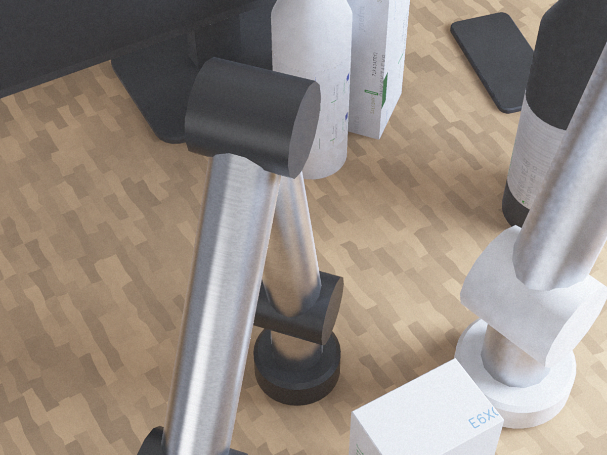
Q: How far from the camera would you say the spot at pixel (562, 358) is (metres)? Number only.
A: 0.869
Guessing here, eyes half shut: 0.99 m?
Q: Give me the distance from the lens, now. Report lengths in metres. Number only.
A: 0.869
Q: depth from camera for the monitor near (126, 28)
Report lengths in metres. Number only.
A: 1.106
